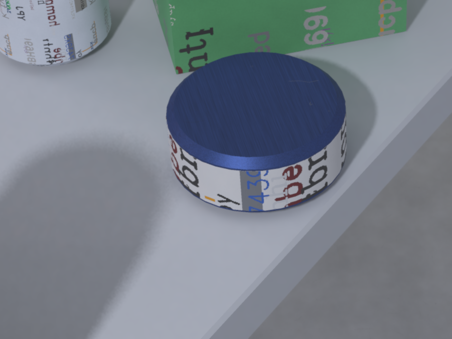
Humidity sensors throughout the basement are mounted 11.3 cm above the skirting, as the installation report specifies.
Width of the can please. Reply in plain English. For the can, the width is 8.3 cm.
